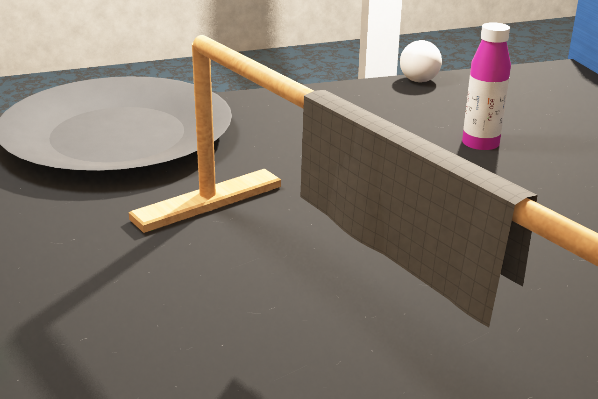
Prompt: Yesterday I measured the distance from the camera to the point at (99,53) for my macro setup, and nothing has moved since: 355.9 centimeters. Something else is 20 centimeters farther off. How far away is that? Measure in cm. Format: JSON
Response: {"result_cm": 375.9}

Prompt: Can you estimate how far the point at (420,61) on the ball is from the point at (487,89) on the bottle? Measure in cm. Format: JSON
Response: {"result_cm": 20}

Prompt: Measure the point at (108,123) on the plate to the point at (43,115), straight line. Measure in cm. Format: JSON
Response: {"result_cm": 7.9}

